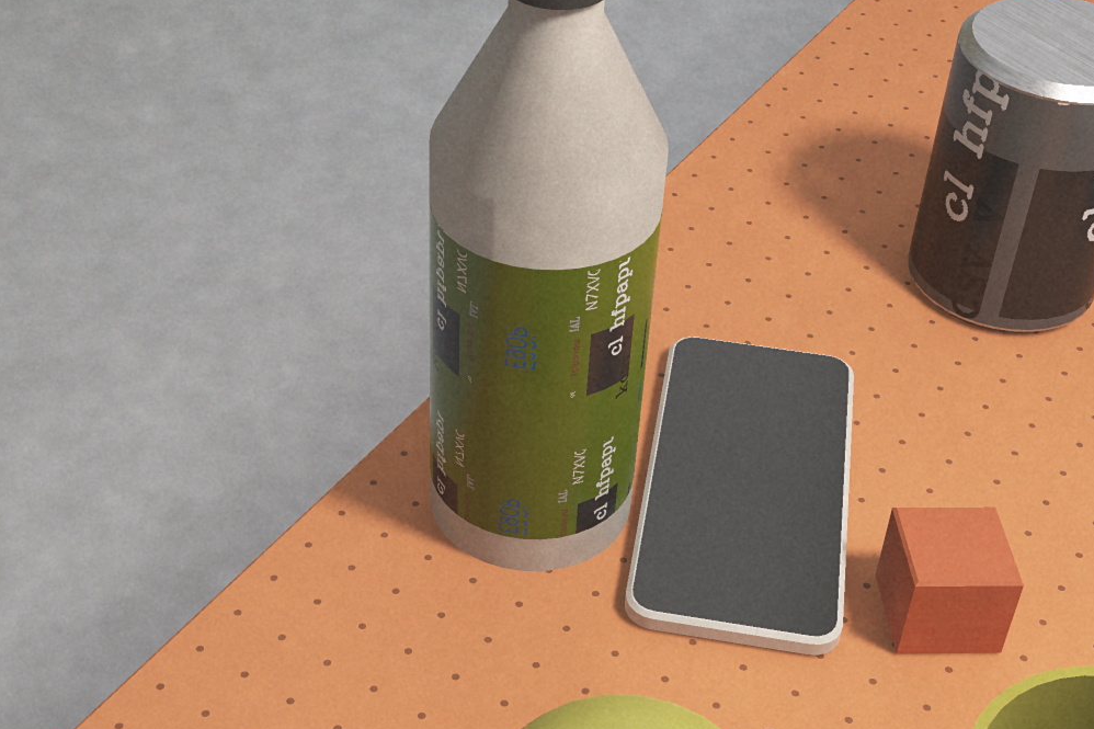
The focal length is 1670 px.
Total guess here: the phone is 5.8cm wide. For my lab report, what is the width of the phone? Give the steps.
Depth ≈ 56.3 cm
Edge pixels: (647, 477), (848, 509)
Span in the image = √((848 − 647)² + (509 − 477)²) = 204 px
Actual span = depth × span in the image ÷ focal length = 56.3 × 204 ÷ 1670 = 6.9 cm
